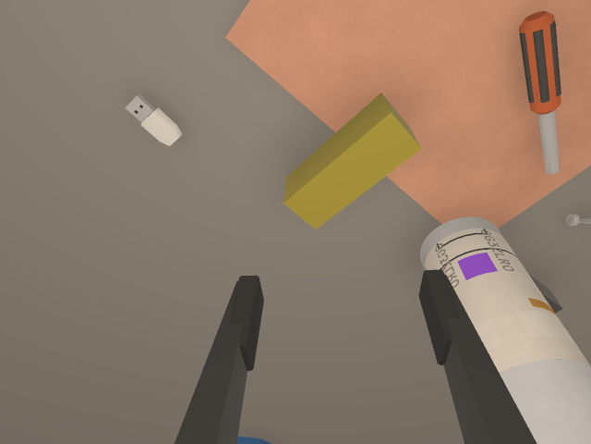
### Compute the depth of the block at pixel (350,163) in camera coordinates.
21 cm

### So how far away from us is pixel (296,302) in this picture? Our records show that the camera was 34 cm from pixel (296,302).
34 cm

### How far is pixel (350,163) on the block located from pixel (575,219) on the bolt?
19 cm

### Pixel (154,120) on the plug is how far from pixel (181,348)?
26 cm

